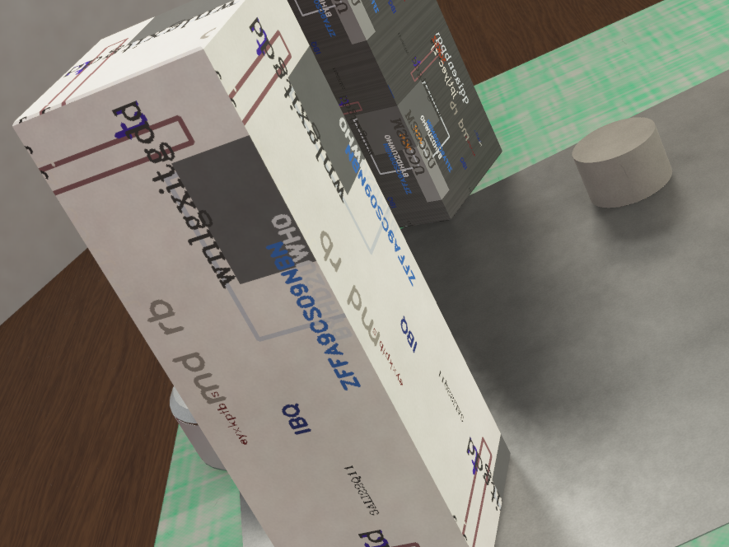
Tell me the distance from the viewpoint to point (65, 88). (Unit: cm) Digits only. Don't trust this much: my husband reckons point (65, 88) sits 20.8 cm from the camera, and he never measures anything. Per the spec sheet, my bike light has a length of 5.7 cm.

35.6

